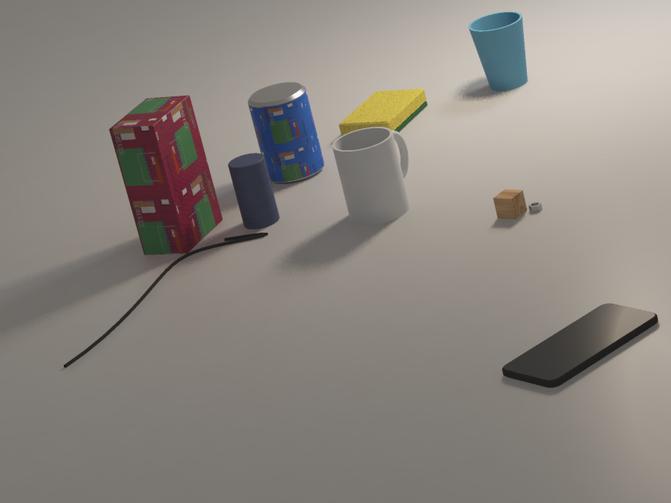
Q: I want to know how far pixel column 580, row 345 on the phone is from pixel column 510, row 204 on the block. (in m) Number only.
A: 0.39
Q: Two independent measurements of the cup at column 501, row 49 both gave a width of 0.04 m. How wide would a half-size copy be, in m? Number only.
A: 0.02
